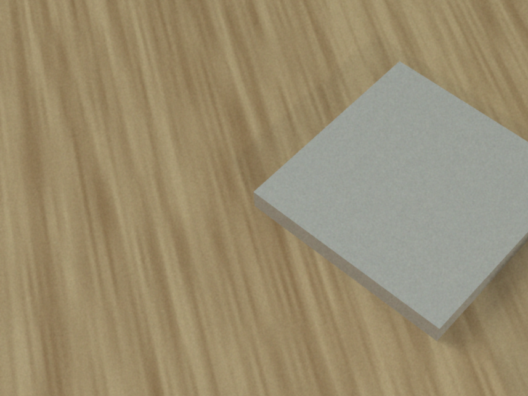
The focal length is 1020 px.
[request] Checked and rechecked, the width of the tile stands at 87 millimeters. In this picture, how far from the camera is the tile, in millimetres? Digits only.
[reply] 374
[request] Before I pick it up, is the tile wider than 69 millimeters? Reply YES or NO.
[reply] YES.
